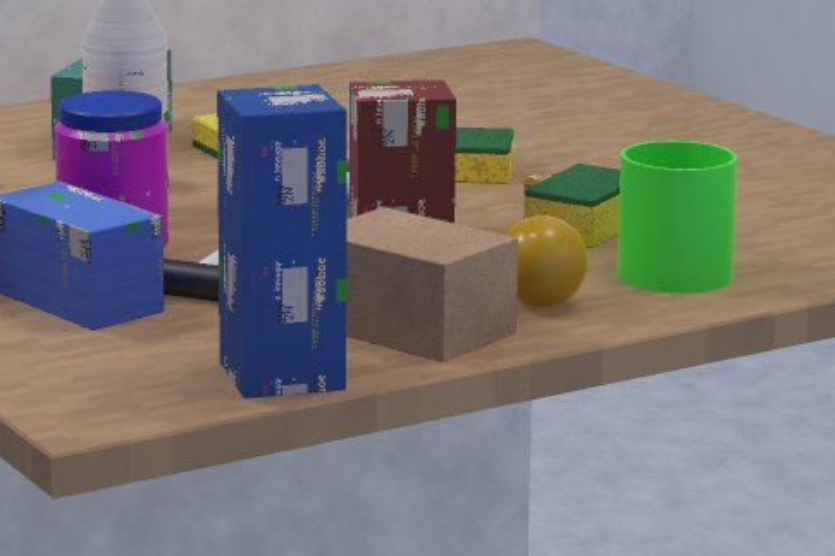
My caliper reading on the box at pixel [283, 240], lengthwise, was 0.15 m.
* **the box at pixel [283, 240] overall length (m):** 0.15
